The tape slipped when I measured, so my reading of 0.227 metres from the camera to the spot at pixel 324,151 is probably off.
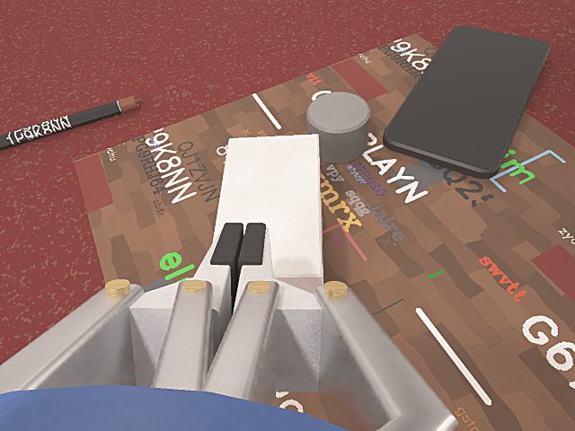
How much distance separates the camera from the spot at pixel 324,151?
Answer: The distance from the camera to the spot at pixel 324,151 is 0.27 metres.
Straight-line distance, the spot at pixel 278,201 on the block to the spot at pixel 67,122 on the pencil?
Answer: The straight-line distance between the spot at pixel 278,201 on the block and the spot at pixel 67,122 on the pencil is 0.207 metres.
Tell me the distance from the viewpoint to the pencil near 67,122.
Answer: Along the camera's viewing axis, the pencil near 67,122 is 0.315 metres out.
